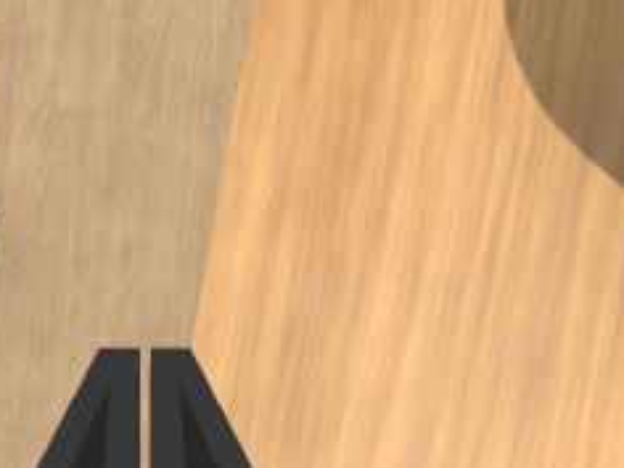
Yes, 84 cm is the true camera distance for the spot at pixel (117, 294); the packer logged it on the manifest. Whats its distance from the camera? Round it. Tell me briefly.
The camera is 84 cm from the spot at pixel (117, 294).
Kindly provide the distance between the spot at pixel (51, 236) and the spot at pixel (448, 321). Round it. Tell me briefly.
Straight line: 67 cm.
